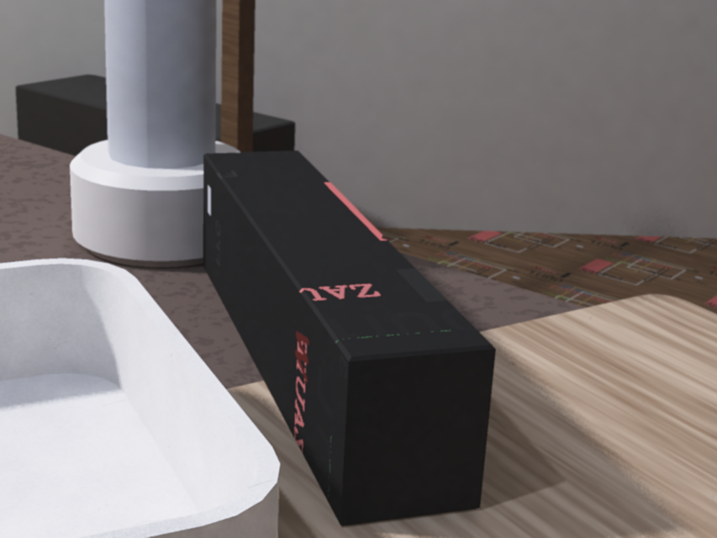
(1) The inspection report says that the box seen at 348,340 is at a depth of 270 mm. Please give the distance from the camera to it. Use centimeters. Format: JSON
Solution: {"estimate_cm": 27}
